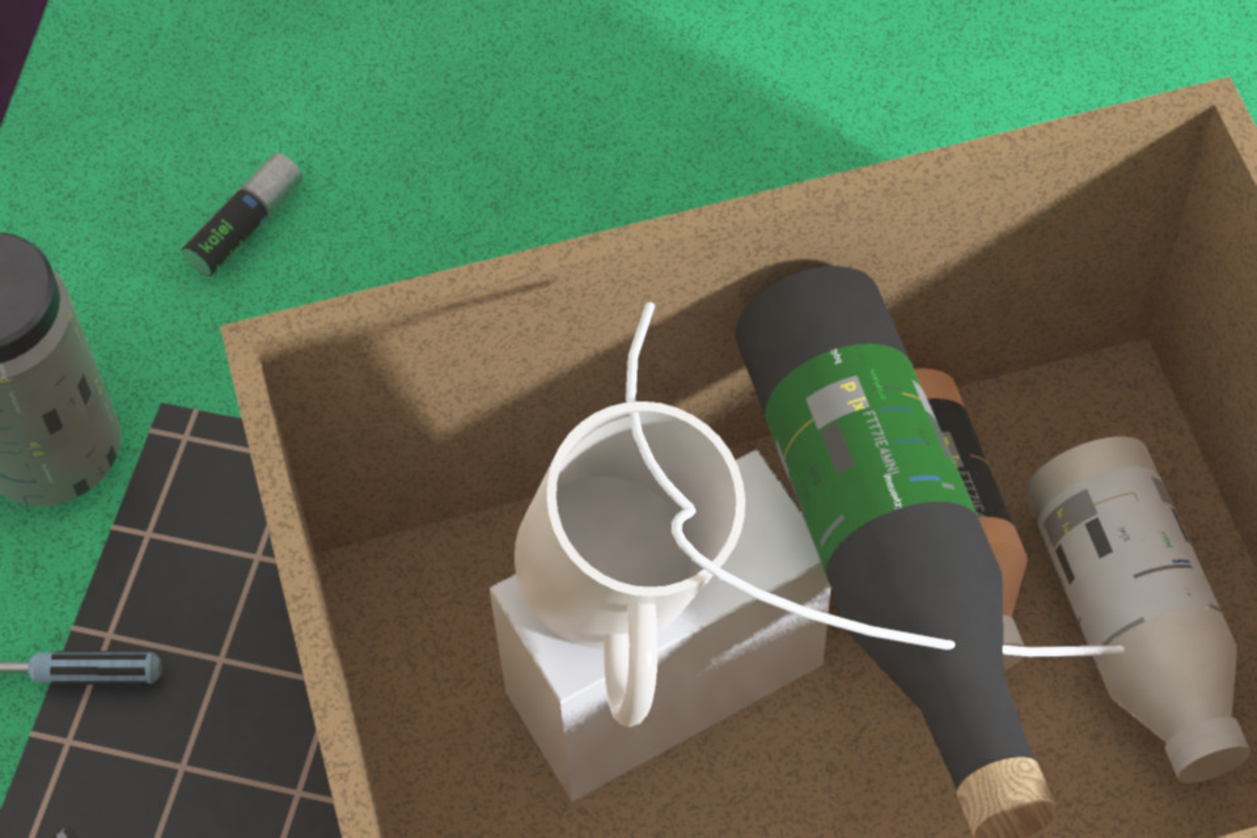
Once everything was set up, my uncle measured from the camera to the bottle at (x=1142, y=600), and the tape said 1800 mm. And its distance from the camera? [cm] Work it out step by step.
Depth ≈ 180.0 cm (as stated)
So the depth is 180.0 cm.
